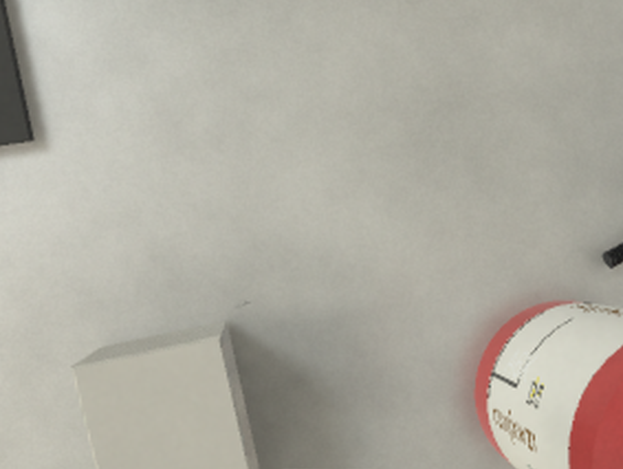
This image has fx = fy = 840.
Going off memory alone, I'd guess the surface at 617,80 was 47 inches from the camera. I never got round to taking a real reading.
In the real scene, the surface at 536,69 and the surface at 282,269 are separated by 4 inches, point to point.
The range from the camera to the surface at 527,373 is 8.6 inches.
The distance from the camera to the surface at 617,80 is 10.5 inches.
